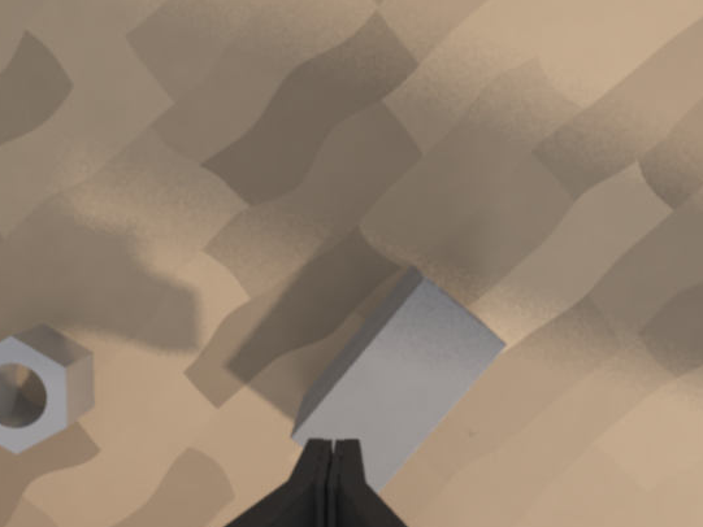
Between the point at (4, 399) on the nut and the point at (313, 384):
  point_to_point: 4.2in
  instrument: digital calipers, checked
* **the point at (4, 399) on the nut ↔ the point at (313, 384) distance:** 4.2in.
